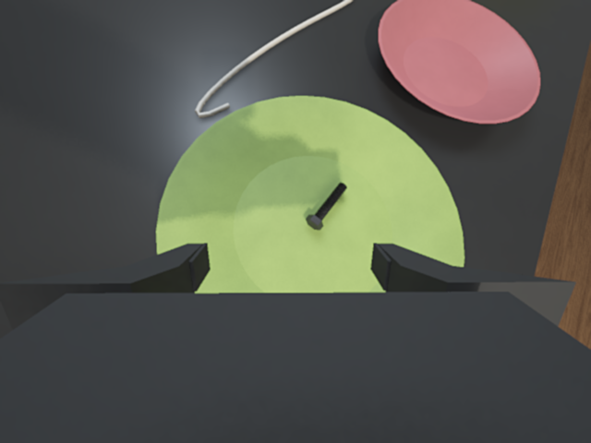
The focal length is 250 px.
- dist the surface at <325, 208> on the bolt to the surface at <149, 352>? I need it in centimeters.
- 16.4cm or so.
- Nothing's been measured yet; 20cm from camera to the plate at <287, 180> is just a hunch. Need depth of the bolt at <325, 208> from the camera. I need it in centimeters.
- Approximately 19.1cm.
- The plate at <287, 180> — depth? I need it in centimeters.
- That's 20.5cm.
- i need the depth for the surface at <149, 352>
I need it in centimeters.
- 3.6cm or so.
